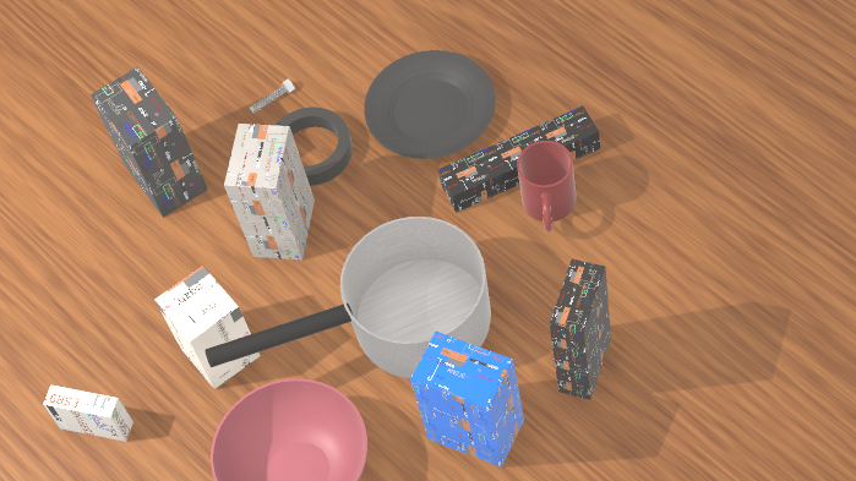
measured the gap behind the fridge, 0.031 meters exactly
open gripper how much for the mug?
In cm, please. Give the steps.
Depth ~ 216.2 cm
Edges: (520, 189), (575, 183)
Size in the image = sqrt((575 - 520)**2 + (189 - 183)**2) = 55 px
Focal length ~ 1800 px
Physical size = depth * size in the image / focal length = 216.2 * 55 / 1800 = 6.6 cm
